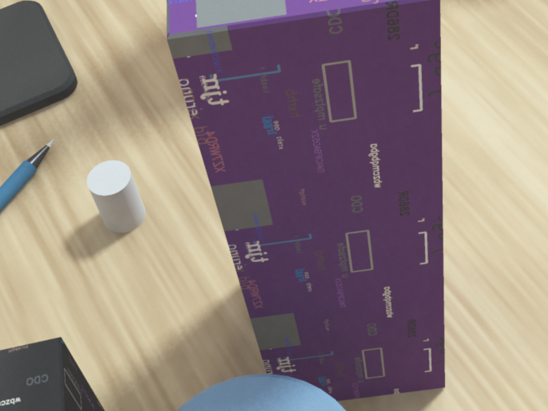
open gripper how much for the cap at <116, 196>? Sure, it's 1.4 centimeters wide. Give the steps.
Real size = 1.4 cm (from the question)
No estimate is needed, so the answer is 1.4 cm.
